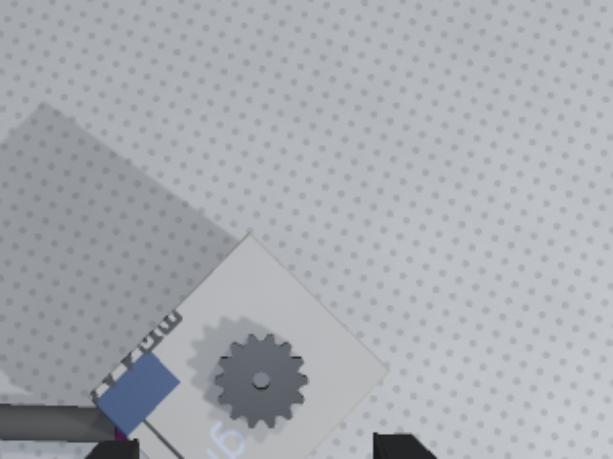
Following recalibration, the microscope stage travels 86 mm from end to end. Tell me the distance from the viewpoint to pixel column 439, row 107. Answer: 404 mm.
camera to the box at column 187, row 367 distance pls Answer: 290 mm.
